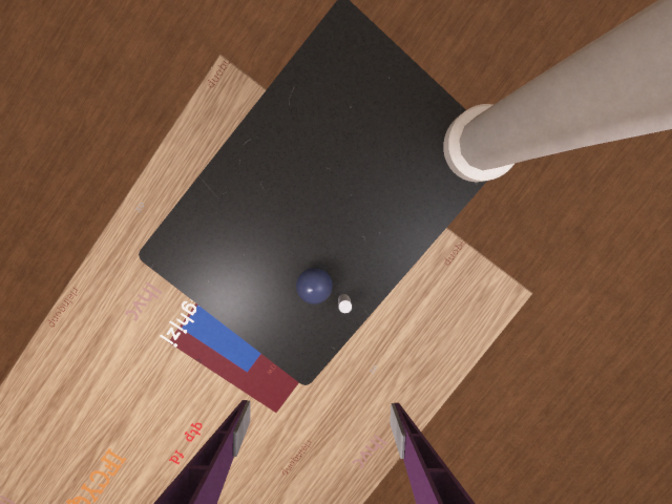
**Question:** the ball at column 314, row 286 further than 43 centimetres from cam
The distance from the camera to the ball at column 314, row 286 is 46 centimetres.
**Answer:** Yes

